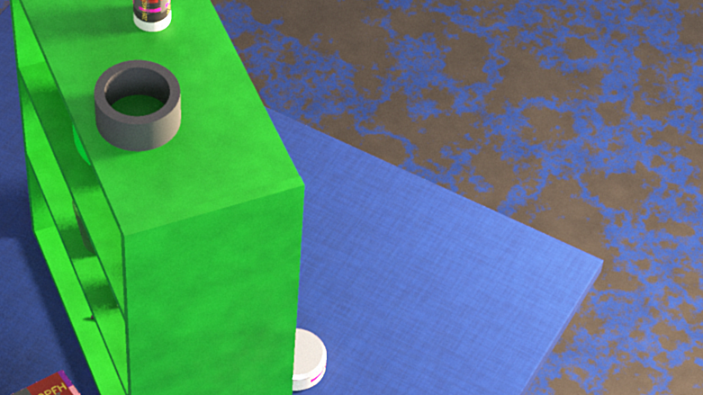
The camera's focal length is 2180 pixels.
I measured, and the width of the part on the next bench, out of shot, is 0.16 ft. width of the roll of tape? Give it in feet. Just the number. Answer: 0.3
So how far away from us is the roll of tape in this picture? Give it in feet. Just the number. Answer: 8.4
